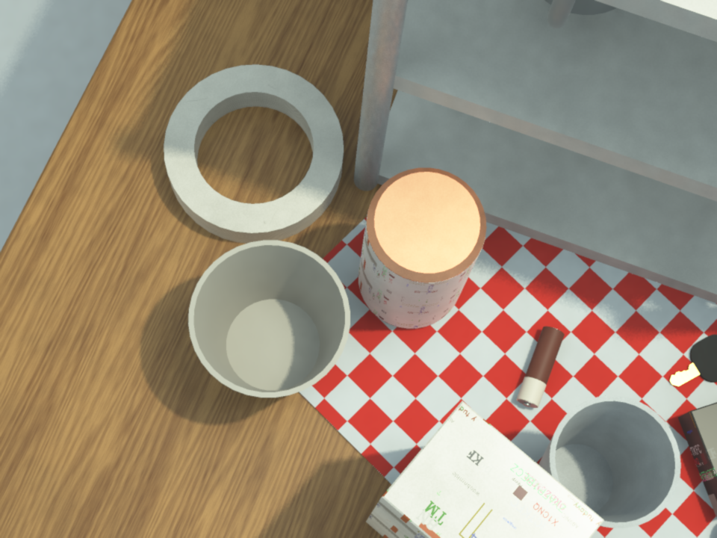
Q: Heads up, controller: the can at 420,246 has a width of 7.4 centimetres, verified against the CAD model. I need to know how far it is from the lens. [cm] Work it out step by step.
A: Real size ≈ 7.4 cm (as stated)
Edge pixels: (364, 239), (477, 257)
Size in pixels = √((477 - 364)² + (257 - 239)²) = 114 px
Focal length ≈ 1250 px
Depth = focal length · real size / size in pixels = 1250 · 7.4 / 114 = 81.1 cm
